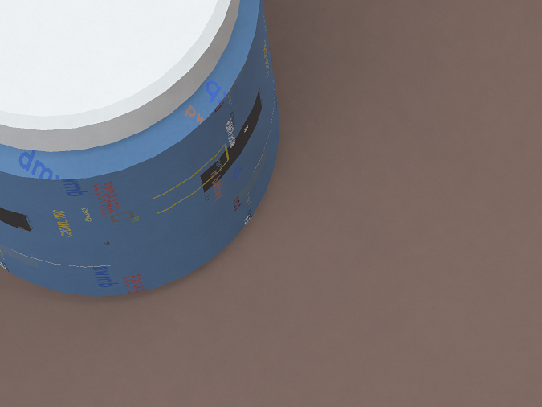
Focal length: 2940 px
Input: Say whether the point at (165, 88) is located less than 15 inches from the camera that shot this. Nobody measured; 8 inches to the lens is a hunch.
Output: no
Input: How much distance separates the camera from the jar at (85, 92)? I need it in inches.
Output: 22
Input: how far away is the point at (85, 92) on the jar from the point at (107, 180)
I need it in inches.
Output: 1
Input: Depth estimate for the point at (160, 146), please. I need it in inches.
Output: 22
